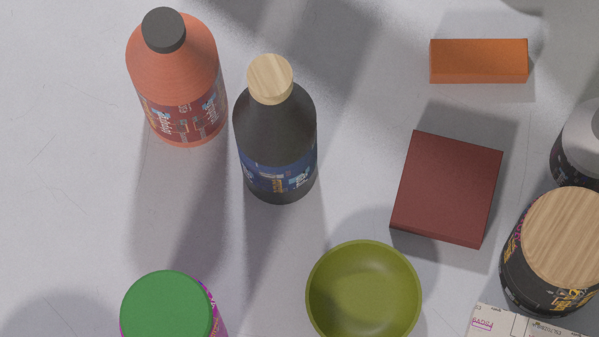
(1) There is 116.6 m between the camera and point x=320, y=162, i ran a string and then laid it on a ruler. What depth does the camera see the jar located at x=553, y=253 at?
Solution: I'd estimate 101.5cm.
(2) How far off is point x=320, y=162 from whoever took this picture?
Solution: About 116.6cm, going by the photo. Is 116.6 m a typo?
